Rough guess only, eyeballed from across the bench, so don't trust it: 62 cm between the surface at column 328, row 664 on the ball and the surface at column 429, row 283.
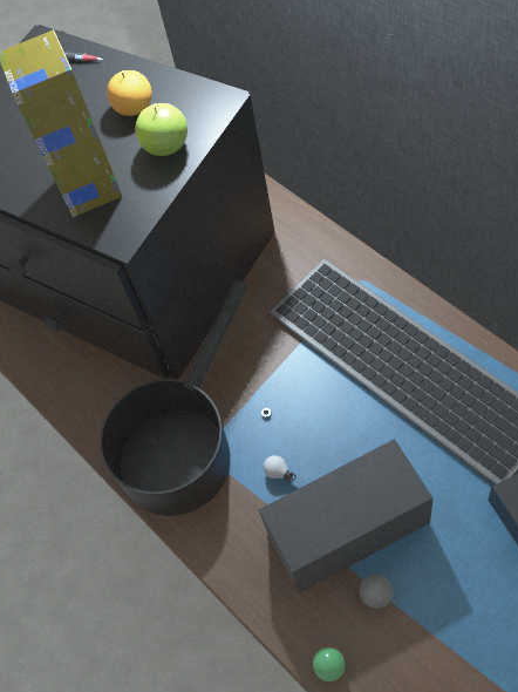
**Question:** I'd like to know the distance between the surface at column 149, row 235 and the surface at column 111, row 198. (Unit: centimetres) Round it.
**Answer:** 8

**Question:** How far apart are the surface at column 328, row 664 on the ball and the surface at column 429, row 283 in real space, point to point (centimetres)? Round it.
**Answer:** 101

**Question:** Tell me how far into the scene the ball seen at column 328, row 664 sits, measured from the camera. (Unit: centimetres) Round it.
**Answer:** 111

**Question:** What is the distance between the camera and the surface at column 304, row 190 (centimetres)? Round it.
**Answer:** 207

